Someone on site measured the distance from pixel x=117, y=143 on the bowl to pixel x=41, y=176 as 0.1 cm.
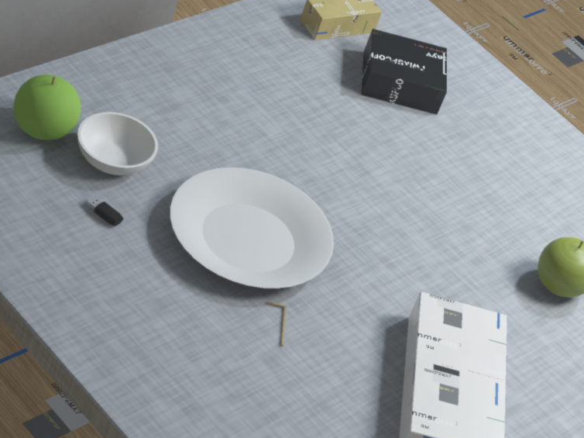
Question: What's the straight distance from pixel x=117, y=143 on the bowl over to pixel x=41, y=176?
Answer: I think there's been a mix-up: it looks like 0.1 m, not 0.1 cm.

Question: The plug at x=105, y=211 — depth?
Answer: 1.78 m

